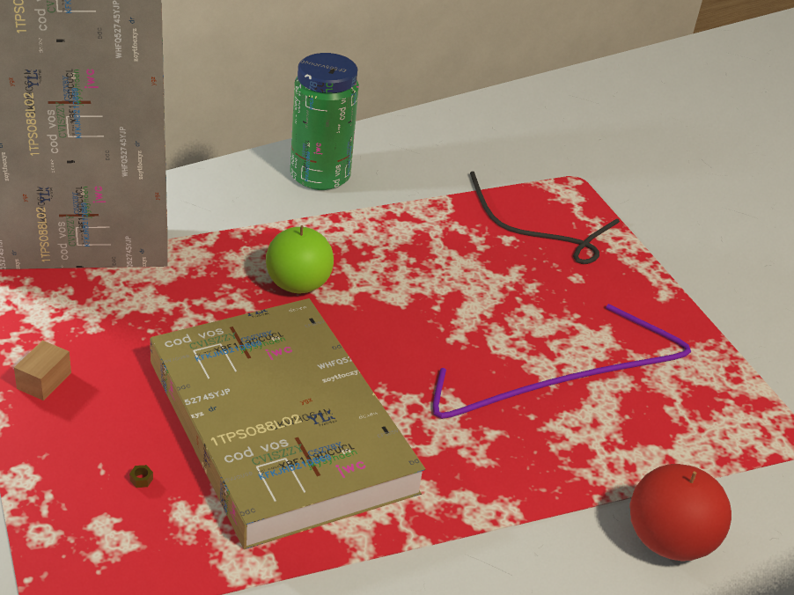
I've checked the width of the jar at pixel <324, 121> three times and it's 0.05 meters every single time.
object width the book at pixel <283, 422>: 0.12 meters
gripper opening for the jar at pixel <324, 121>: 0.05 meters
